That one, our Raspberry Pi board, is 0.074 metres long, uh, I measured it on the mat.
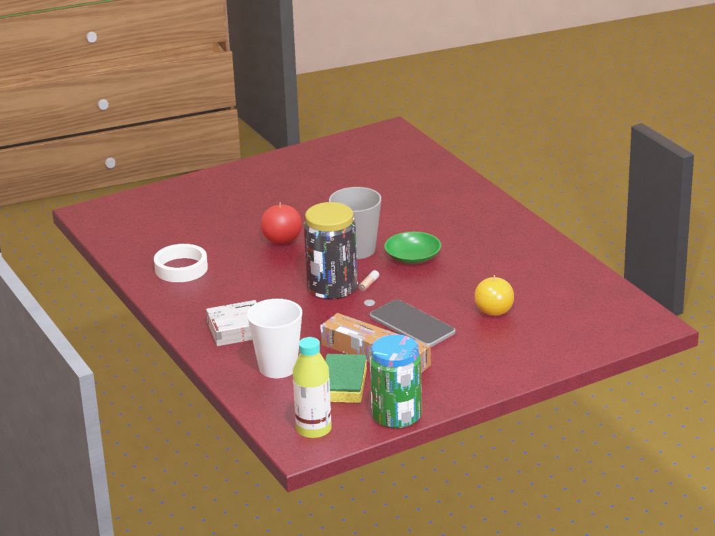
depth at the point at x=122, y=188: 4.86 metres
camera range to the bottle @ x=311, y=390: 2.65 metres
